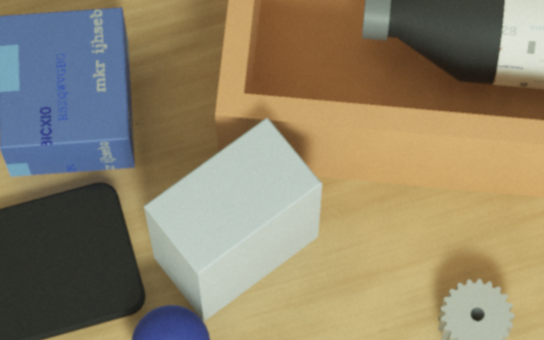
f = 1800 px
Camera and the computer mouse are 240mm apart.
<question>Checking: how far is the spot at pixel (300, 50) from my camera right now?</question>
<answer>Roughly 974mm.</answer>
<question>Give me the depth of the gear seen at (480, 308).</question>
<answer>It's 908mm away.</answer>
